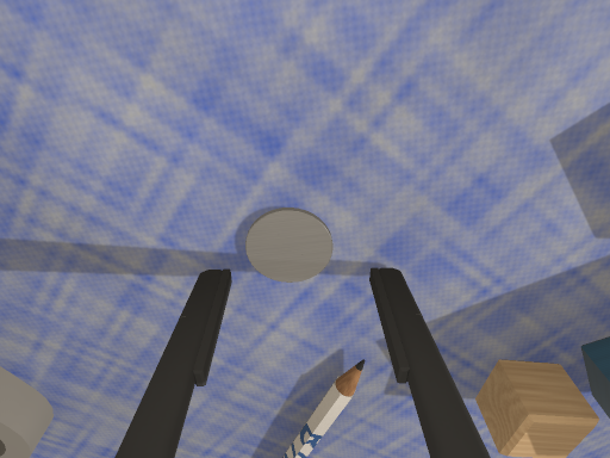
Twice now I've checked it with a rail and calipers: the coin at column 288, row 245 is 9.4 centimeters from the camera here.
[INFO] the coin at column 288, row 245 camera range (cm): 9.4
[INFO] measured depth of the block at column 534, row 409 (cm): 10.5
